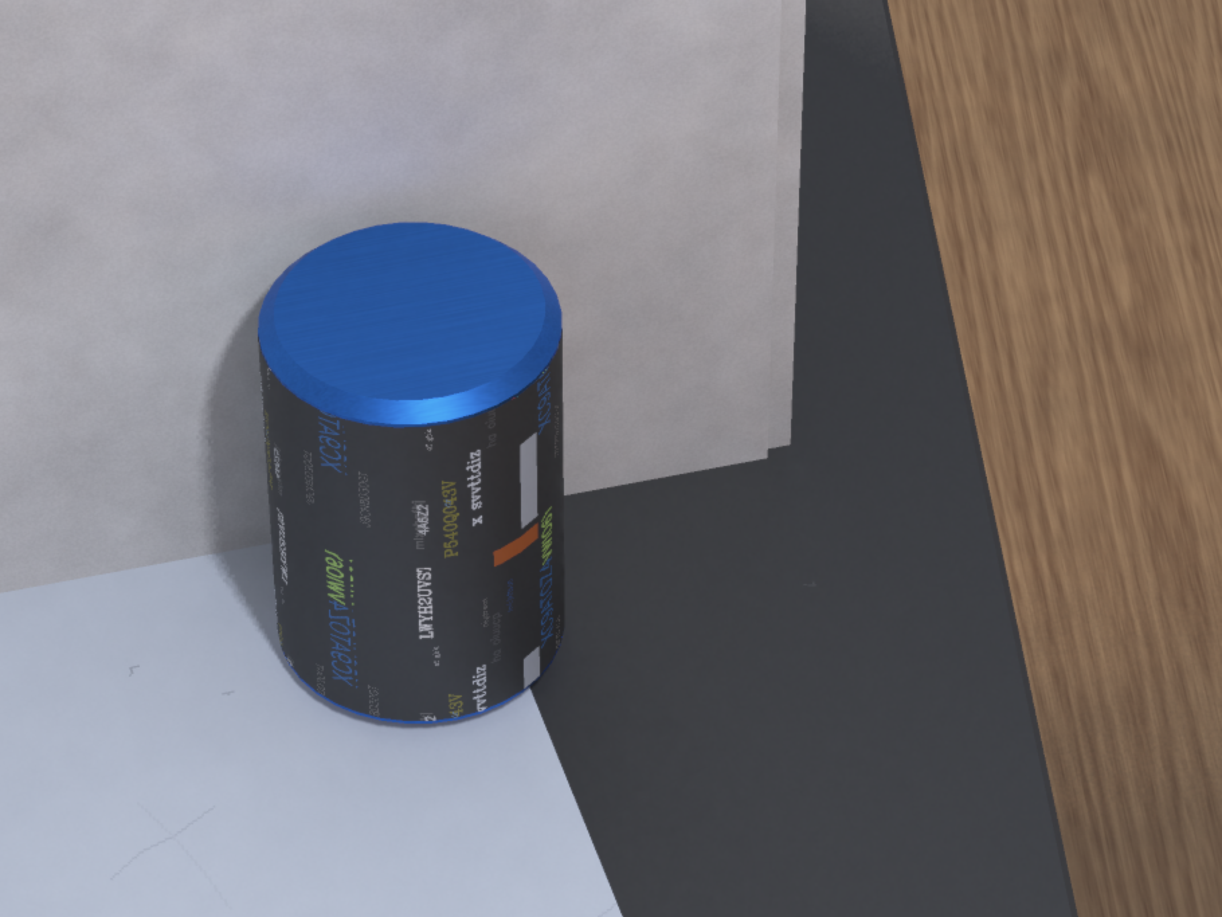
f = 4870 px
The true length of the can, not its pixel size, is 126 mm.
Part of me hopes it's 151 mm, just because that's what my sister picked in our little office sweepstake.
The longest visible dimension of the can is 126 mm.
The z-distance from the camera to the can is 1167 mm.
